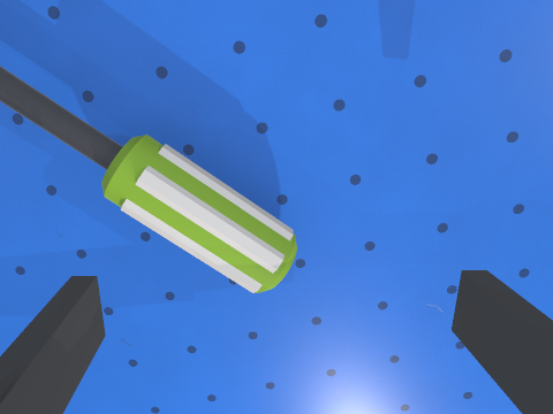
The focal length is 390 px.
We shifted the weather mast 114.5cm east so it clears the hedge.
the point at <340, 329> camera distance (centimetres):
16.9
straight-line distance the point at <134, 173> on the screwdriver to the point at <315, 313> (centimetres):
9.5
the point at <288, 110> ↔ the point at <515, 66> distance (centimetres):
7.7
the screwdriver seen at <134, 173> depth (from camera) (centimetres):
11.7
